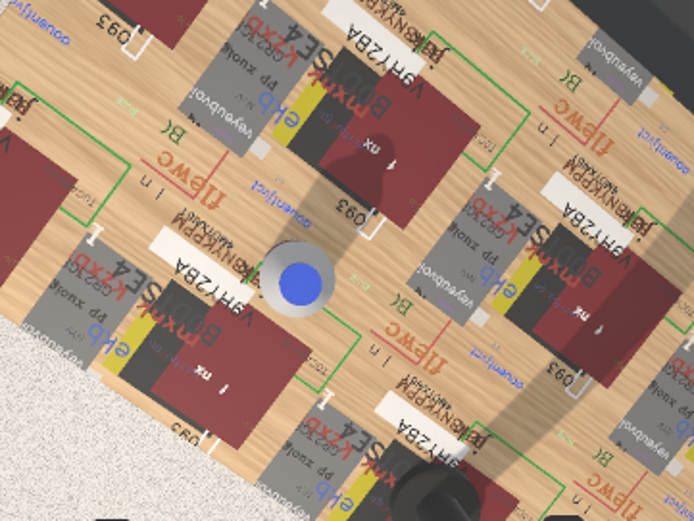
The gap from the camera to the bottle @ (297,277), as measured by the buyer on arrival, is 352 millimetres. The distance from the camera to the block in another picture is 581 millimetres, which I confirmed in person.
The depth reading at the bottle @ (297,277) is 352 millimetres.
